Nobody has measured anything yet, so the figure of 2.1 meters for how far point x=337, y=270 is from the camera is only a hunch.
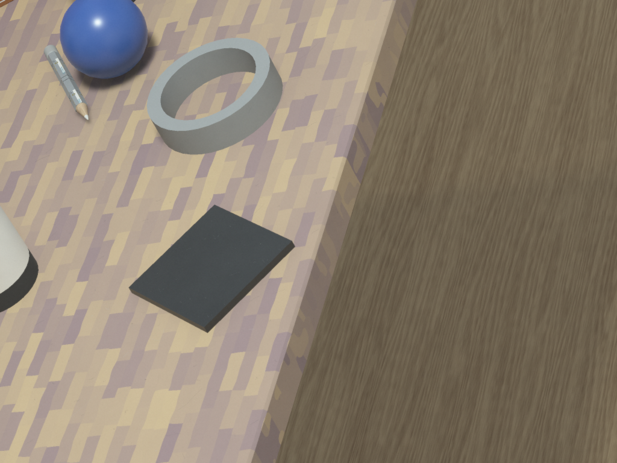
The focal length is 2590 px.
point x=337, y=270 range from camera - 3.13 meters
